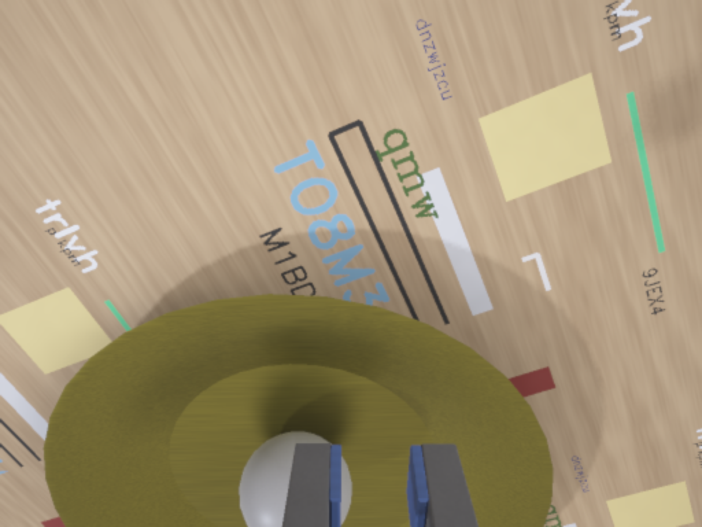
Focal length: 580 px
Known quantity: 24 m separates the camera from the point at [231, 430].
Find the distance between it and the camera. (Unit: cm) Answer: About 24 centimetres, going by the photo. Is 24 m a typo?
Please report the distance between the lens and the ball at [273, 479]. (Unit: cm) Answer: Approx. 20 centimetres
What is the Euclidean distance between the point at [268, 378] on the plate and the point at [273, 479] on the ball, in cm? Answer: Approx. 4 centimetres
